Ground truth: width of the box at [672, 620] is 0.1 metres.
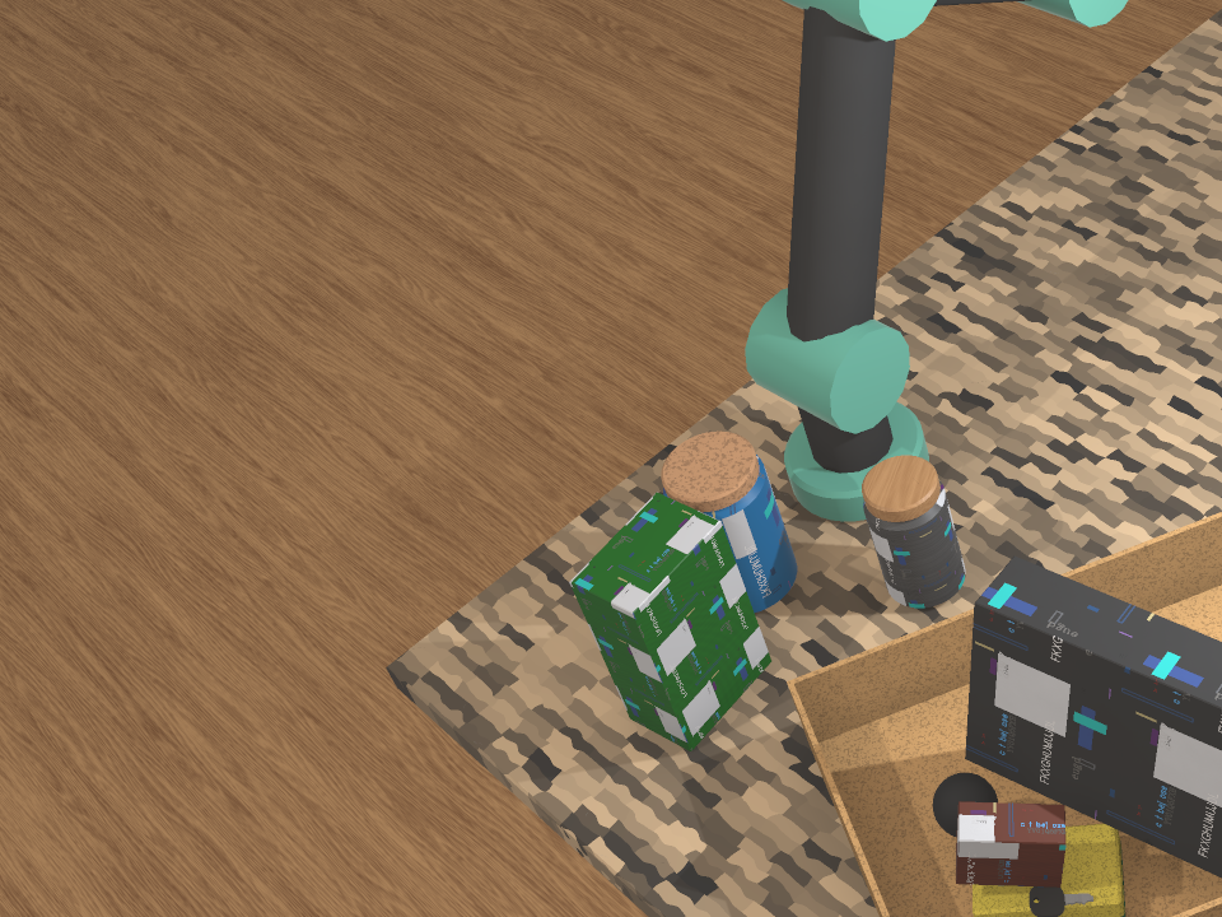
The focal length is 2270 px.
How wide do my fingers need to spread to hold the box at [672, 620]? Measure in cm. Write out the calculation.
Real size ~ 10.0 cm (your figure)
Answer: 10.0 cm
